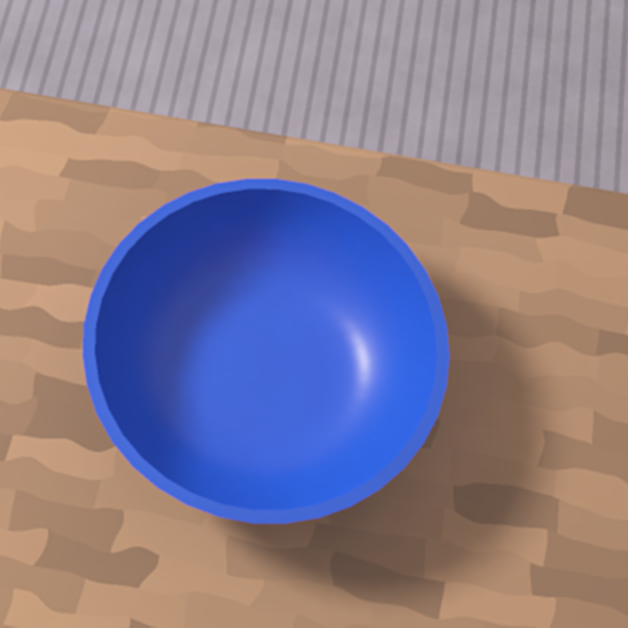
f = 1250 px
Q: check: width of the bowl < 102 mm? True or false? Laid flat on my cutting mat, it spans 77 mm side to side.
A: true
